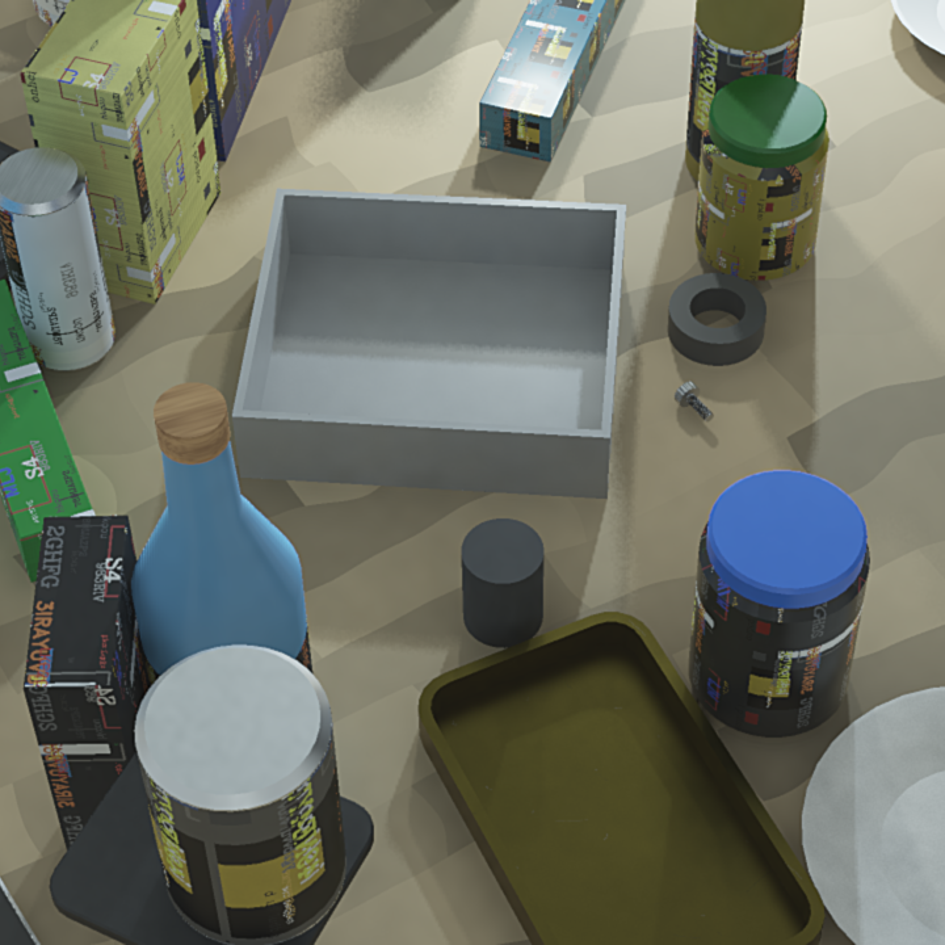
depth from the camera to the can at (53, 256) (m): 1.36
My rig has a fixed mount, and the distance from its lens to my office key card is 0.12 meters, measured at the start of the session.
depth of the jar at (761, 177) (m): 1.39
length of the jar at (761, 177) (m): 0.12
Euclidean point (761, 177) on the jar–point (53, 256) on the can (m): 0.4
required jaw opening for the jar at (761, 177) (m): 0.07
